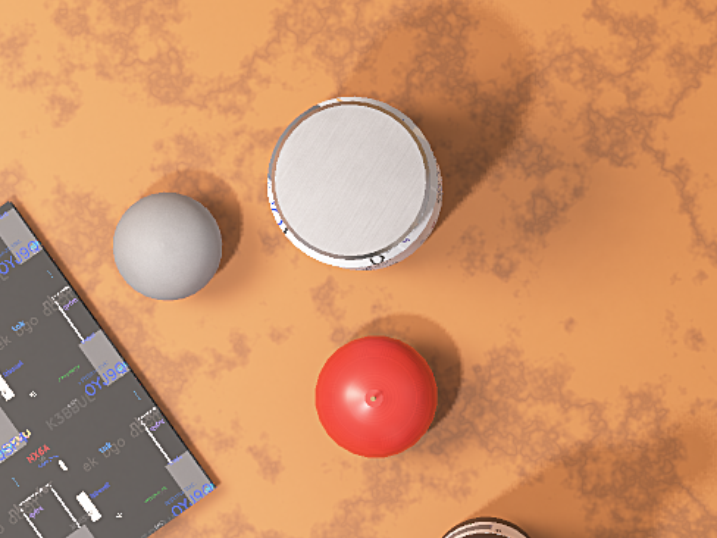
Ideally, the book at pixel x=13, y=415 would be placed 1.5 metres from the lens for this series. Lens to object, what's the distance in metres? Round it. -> Approximately 1.6 metres.
